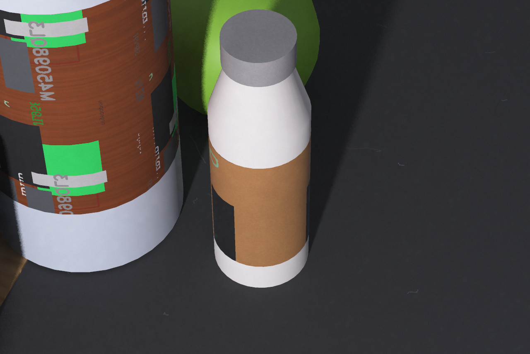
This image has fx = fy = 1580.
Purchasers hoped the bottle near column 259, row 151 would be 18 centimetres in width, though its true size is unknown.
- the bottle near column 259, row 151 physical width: 4.1 centimetres
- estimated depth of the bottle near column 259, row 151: 62.9 centimetres
